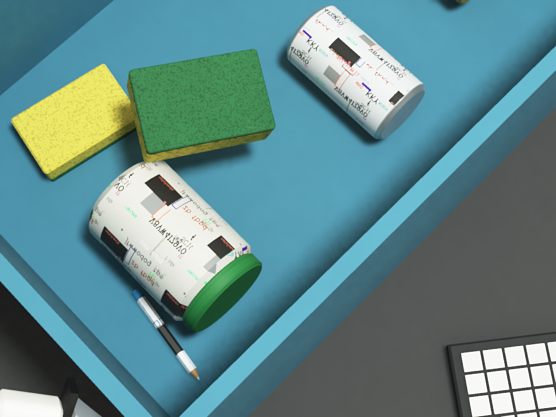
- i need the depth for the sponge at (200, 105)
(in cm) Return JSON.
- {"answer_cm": 74.7}
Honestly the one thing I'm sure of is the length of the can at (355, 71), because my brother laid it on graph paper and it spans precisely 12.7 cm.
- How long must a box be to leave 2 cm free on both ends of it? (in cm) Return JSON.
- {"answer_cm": 16.7}
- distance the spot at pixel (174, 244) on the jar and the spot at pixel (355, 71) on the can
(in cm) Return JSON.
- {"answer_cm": 22.2}
